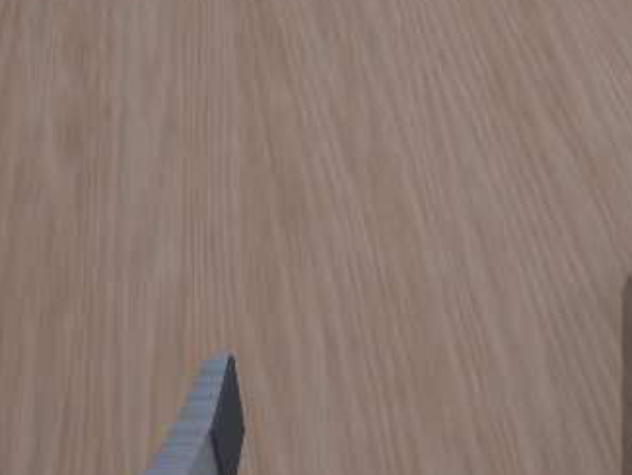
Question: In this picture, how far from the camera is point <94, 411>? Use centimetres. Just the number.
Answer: 17.3

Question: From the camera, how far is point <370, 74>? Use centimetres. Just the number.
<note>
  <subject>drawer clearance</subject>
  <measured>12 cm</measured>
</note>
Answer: 24.5

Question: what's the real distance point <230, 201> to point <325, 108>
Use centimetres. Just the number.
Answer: 6.1

